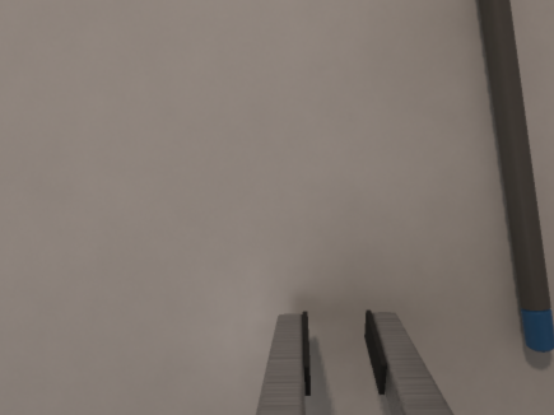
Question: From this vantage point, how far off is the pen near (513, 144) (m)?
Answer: Roughly 0.094 m.

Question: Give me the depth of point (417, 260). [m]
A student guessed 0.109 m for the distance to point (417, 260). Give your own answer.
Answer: The camera is 0.106 m from point (417, 260).

